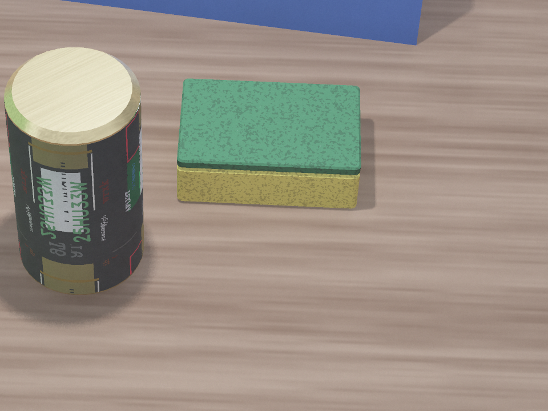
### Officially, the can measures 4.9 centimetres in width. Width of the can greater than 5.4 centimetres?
No

